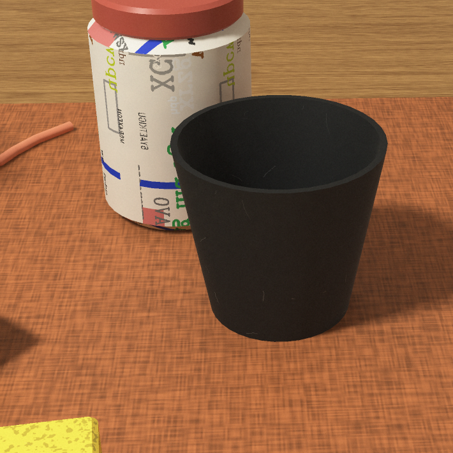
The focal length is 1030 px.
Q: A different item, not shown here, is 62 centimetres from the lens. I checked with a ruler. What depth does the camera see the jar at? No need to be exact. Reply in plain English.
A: Along the camera's viewing axis, the jar is 48 centimetres out.
